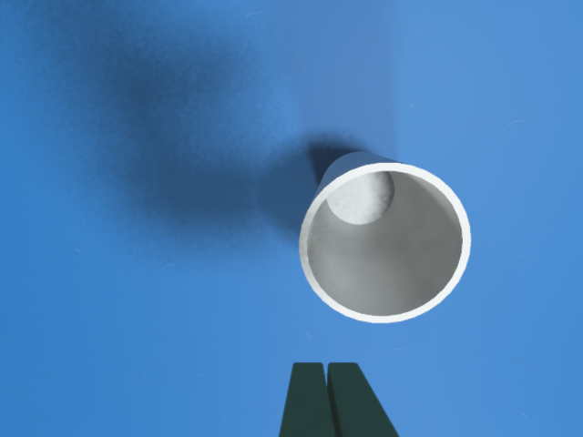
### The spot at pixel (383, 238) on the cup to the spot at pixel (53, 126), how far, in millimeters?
203 mm

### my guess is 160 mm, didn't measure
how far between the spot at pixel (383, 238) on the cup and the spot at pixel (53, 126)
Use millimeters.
203 mm

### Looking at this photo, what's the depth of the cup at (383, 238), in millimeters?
249 mm

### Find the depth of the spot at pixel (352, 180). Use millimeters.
267 mm

